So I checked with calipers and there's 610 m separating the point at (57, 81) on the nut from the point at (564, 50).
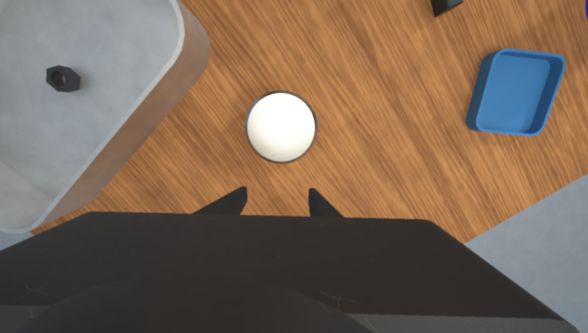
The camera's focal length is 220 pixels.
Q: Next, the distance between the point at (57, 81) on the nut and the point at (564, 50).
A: Roughly 614 mm. The 610 m figure must have the wrong number or unit.
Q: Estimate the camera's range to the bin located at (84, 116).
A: 279 mm
